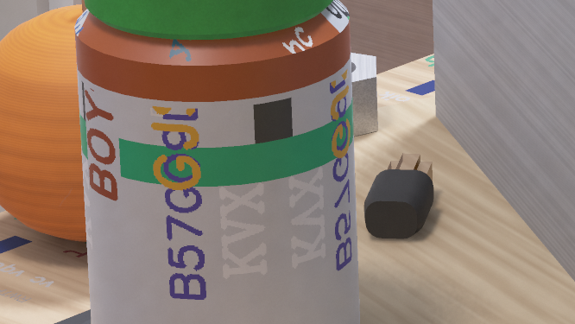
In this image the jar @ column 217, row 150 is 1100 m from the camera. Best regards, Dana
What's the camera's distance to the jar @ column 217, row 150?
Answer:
I think there's been a mix-up: it looks like 1060 millimetres, not 1100 m.
